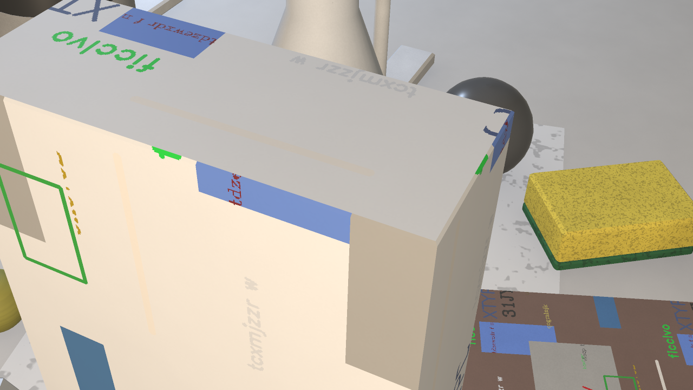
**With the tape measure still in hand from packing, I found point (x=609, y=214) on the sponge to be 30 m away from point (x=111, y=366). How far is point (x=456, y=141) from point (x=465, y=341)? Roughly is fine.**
9 cm

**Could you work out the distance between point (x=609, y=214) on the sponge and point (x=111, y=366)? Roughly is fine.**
30 m can't be right. It looks like about 30 cm.

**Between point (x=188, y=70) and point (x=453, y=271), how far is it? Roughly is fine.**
10 cm

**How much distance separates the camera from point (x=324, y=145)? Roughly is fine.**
22 cm

